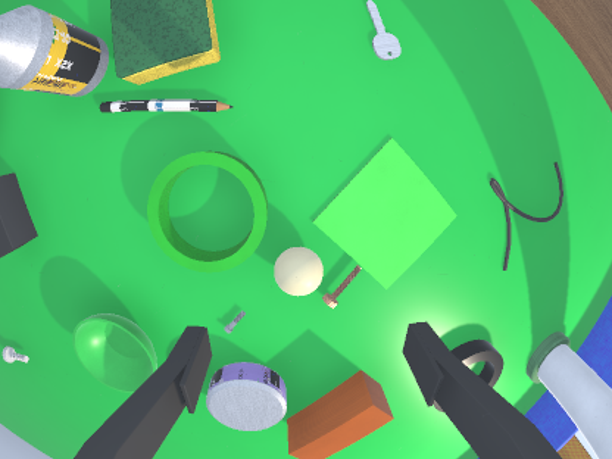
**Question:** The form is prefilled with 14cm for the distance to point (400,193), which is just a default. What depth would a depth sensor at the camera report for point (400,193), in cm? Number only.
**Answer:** 24.8

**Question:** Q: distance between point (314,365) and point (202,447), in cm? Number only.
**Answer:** 22.9

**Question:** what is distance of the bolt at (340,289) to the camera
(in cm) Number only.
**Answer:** 25.9

